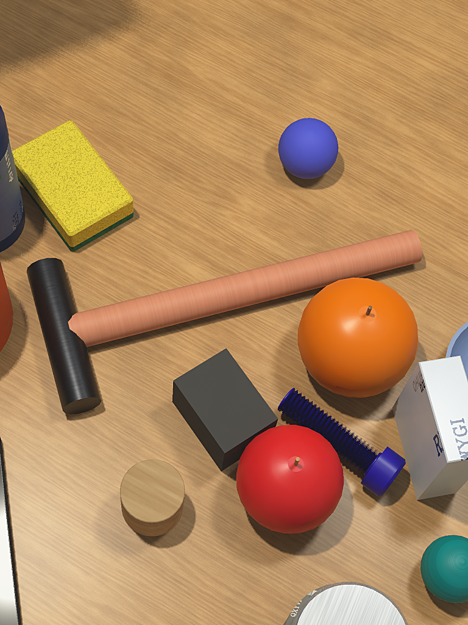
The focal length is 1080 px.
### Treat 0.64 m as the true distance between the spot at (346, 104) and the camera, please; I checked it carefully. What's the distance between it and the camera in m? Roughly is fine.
0.64

